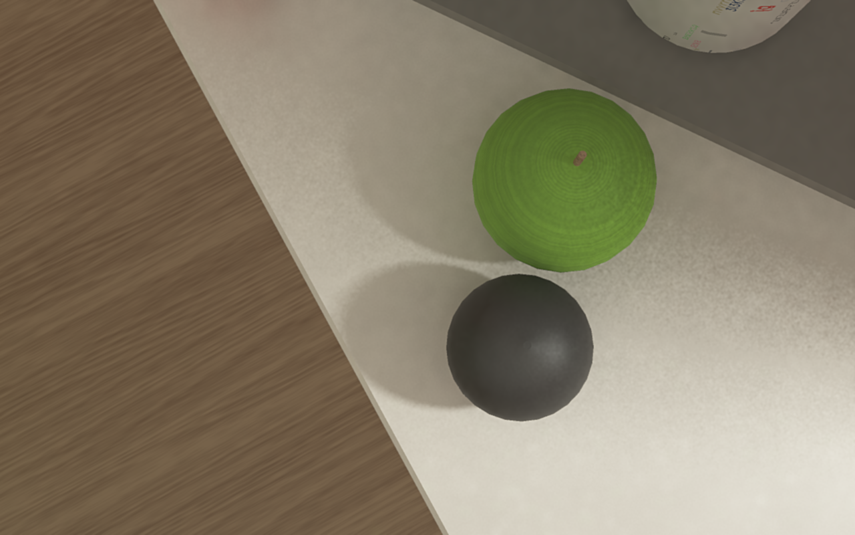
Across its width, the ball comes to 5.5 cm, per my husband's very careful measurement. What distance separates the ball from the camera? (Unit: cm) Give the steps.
True span = 5.5 cm, as given
Edges: (468, 295), (571, 399)
Span in the image = √((571 - 468)² + (399 - 295)²) = 146 px
Focal length ≈ 910 px
Distance from the camera = focal length × true span / span in the image = 910 × 5.5 / 146 = 34.3 cm
